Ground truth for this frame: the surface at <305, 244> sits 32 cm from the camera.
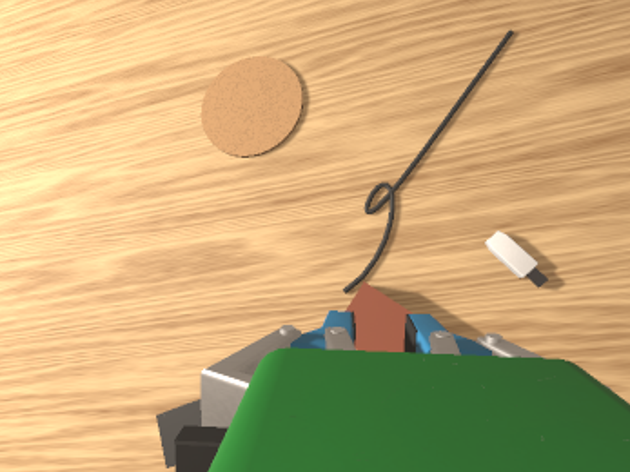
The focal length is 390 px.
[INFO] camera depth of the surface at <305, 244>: 32 cm
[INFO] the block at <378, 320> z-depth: 26.8 cm
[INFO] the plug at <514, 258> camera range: 26.9 cm
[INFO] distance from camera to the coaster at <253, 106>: 35.4 cm
